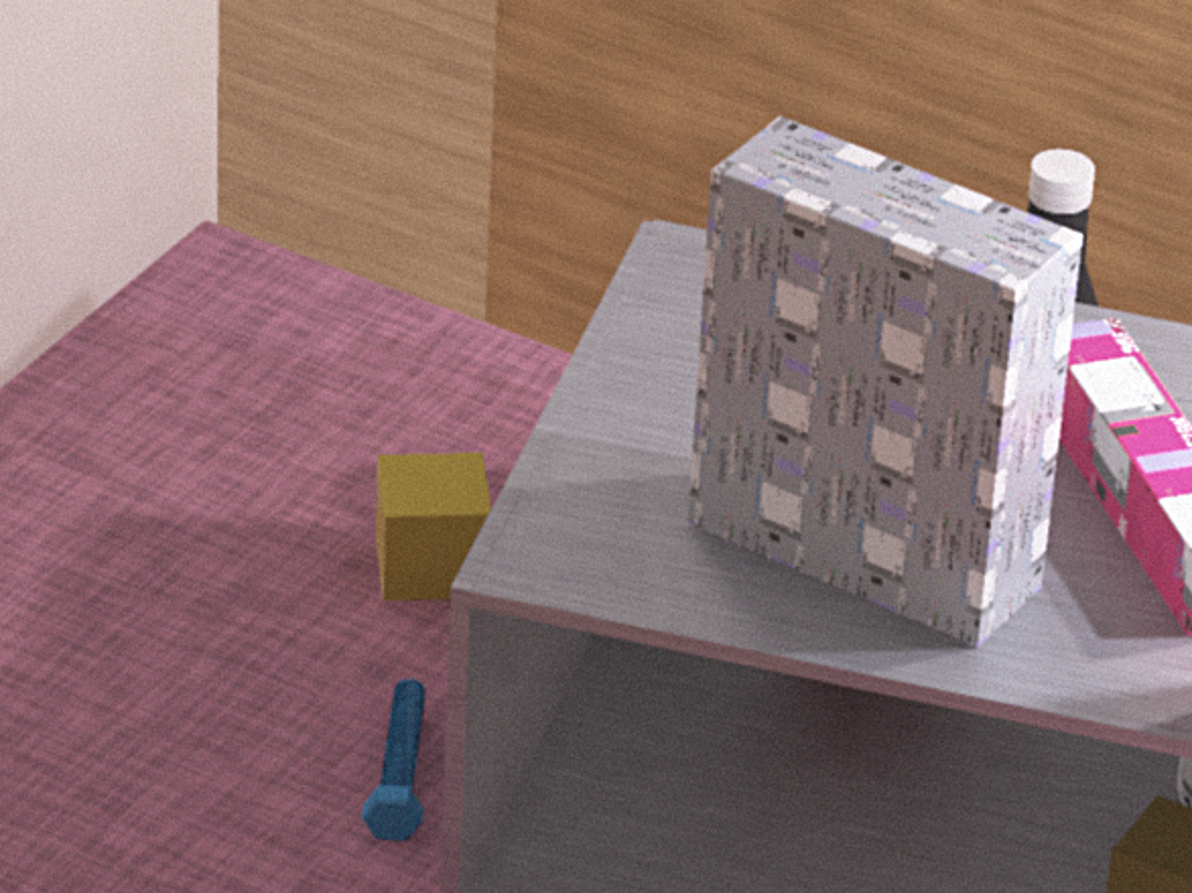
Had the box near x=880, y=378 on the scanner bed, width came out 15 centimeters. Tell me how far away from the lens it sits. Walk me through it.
Real size ~ 15.0 cm (given)
Endpoints: (699, 360), (1060, 402)
Apparent size = sqrt((1060 - 699)**2 + (402 - 360)**2) = 363 px
Focal length ~ 5750 px
Distance from the camera = focal length * real size / apparent size = 5750 * 15.0 / 363 = 237.6 cm
